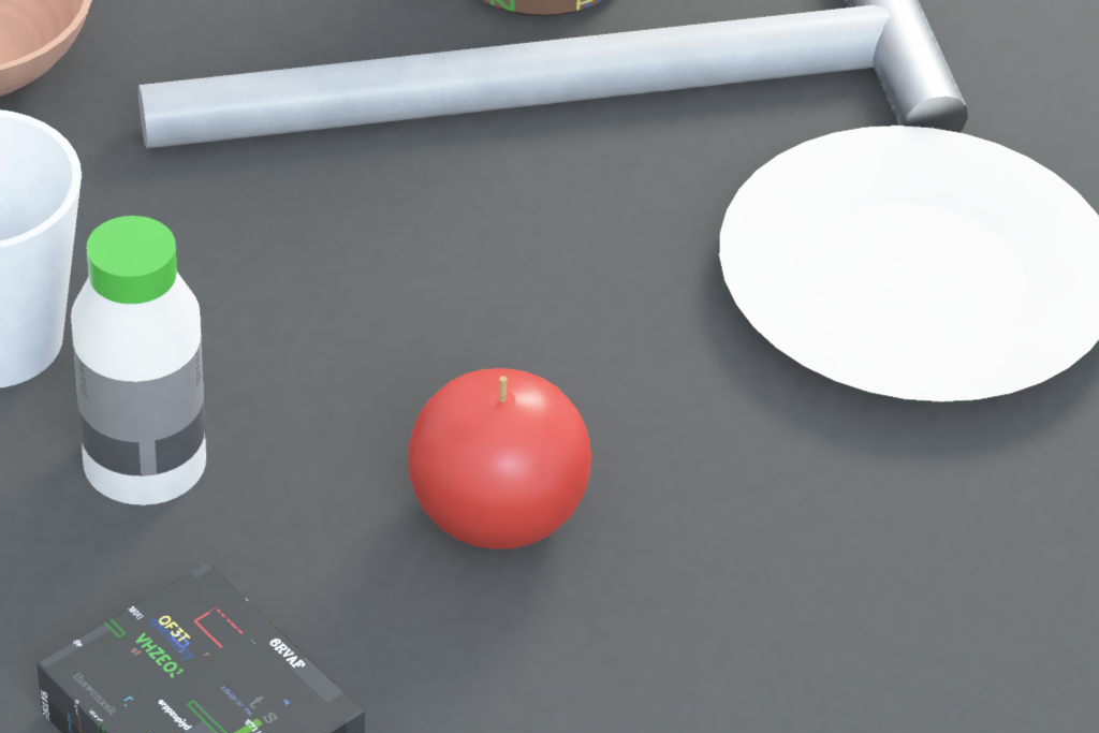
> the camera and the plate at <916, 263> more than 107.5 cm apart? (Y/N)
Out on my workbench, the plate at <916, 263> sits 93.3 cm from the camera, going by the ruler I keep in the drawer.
N
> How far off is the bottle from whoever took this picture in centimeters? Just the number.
83.1
